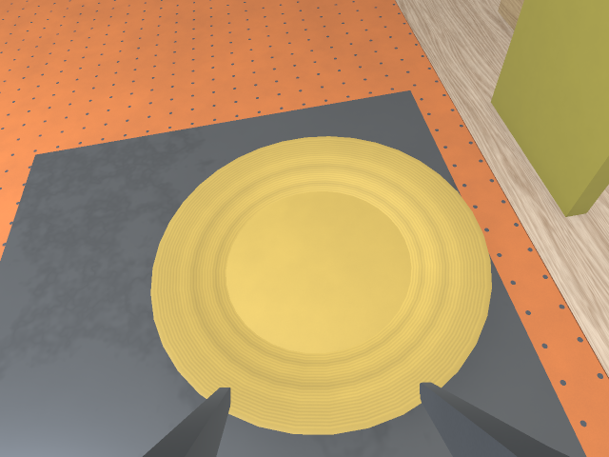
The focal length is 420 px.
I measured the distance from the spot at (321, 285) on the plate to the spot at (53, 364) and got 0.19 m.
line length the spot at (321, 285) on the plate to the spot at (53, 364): 0.19 m
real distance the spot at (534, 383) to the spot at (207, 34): 0.49 m
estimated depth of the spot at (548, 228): 1.28 m
